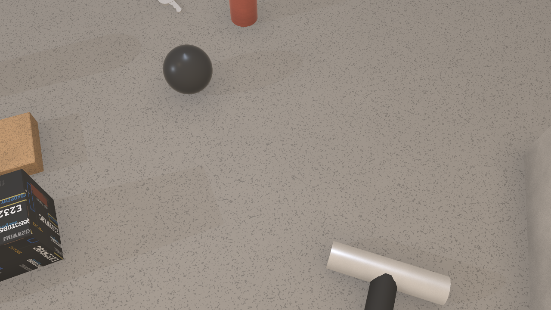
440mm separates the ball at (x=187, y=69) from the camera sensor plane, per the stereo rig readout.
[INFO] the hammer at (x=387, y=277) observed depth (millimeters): 364
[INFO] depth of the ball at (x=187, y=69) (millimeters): 440
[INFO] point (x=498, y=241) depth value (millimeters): 404
